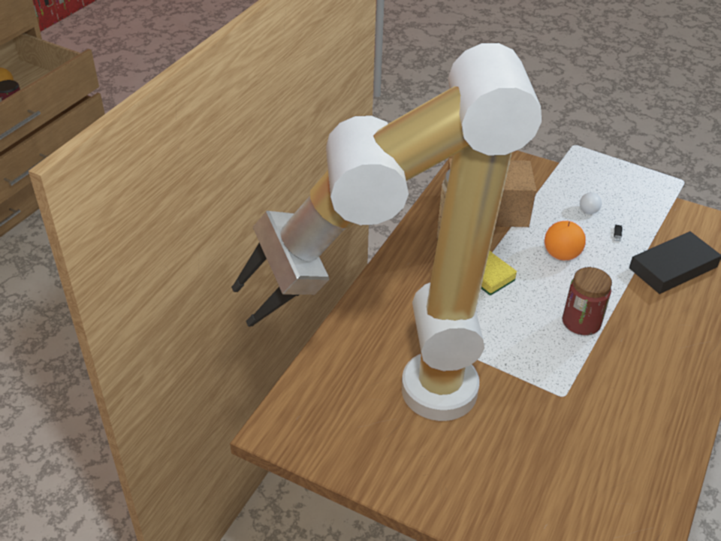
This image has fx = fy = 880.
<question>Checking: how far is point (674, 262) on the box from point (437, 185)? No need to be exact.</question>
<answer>0.49 meters</answer>
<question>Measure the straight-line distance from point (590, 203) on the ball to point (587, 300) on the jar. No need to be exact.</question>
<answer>0.33 meters</answer>
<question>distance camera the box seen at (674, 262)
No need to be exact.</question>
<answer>1.59 meters</answer>
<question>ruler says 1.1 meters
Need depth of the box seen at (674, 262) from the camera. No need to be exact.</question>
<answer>1.1 meters</answer>
